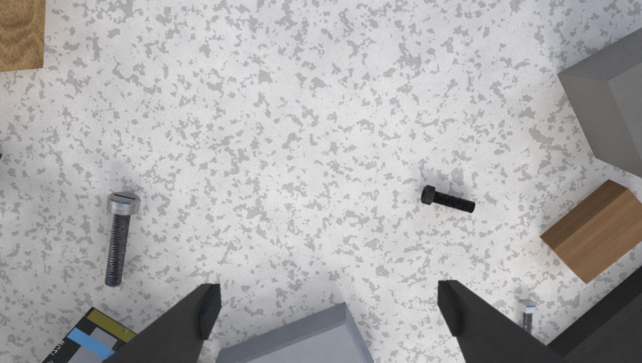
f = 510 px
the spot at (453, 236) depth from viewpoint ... 257 mm
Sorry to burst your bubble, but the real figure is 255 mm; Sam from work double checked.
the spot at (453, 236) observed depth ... 255 mm
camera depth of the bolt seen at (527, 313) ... 259 mm
